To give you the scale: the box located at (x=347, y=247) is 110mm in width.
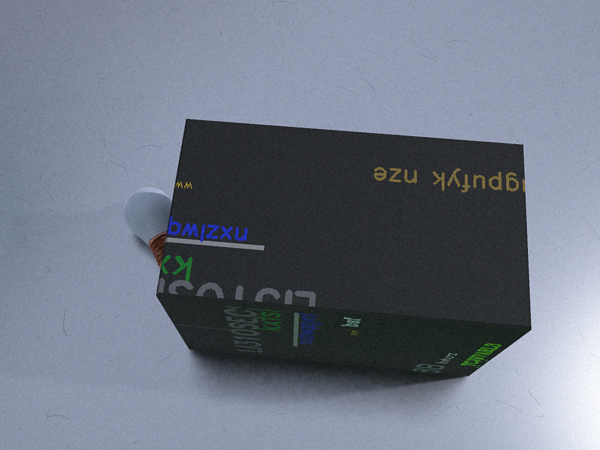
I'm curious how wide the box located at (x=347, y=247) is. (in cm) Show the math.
Physical span ≈ 11.0 cm (your figure)
No estimate is needed, so the answer is 11.0 cm.
